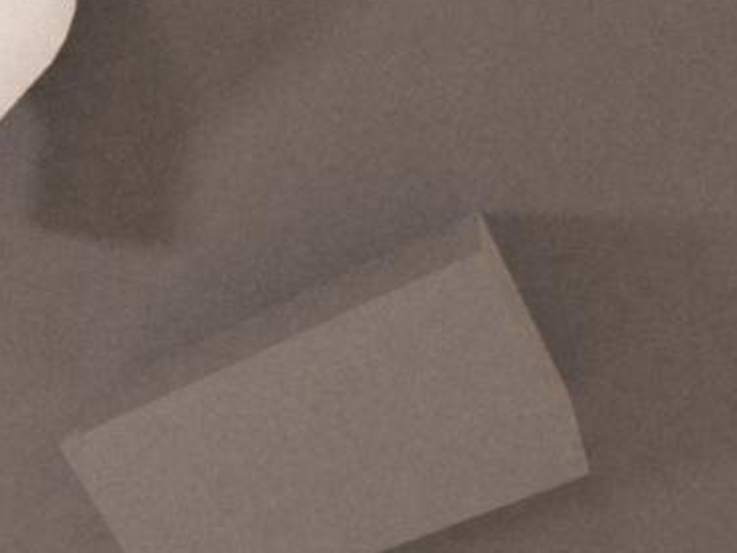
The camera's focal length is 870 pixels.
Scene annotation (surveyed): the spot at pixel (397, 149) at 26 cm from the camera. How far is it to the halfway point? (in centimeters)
13 cm
